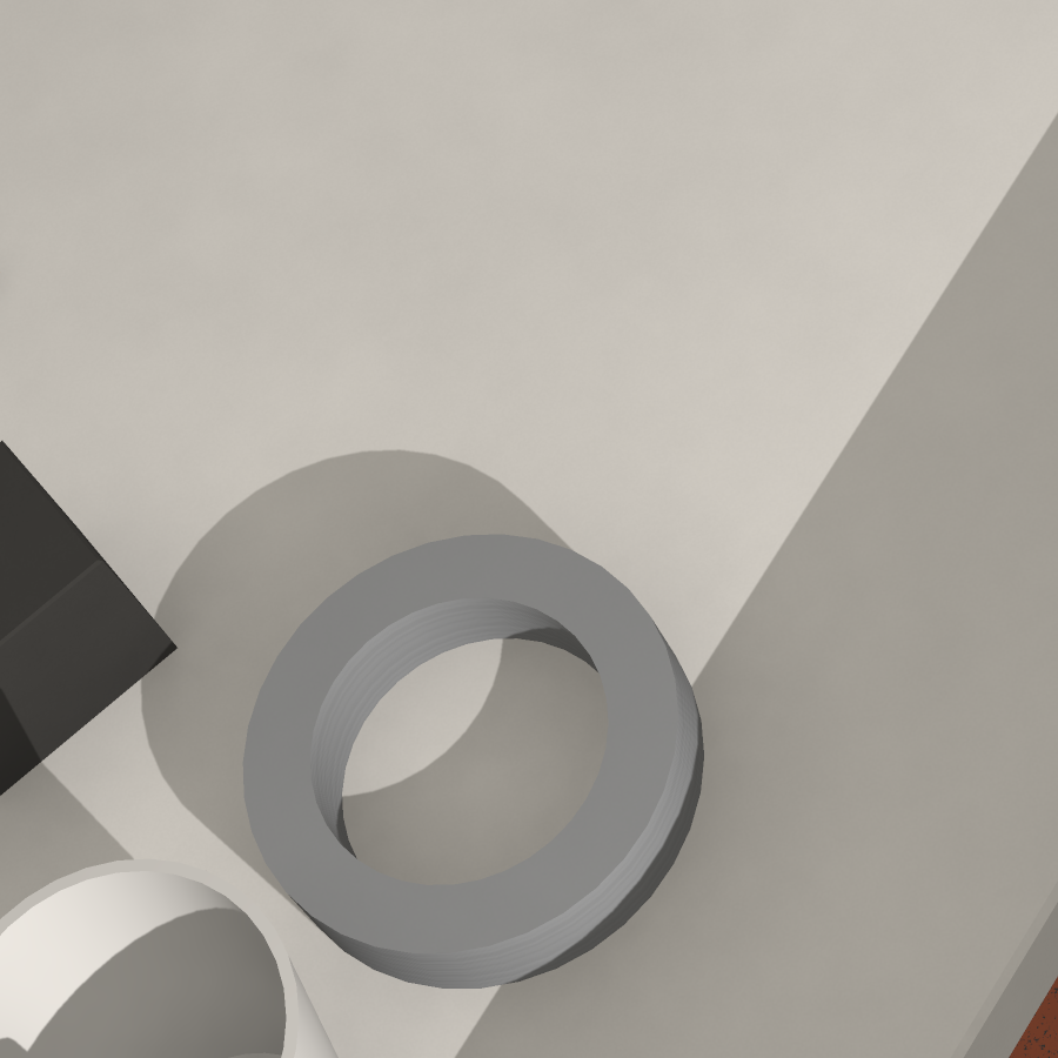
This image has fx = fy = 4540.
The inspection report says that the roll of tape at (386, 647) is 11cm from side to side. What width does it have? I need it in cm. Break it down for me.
True span ≈ 11.0 cm (from the question)
No estimate is needed, so the answer is 11.0 cm.
